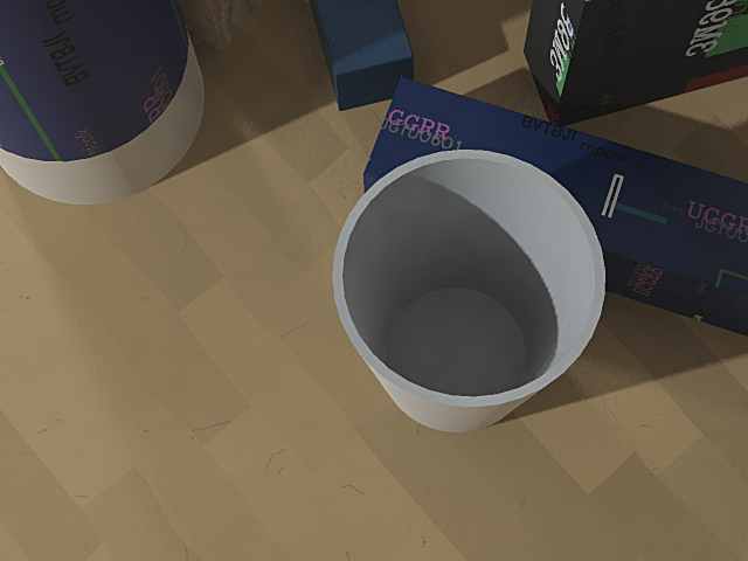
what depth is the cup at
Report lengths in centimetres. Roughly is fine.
46
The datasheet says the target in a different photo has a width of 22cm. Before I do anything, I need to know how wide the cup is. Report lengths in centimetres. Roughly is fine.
8
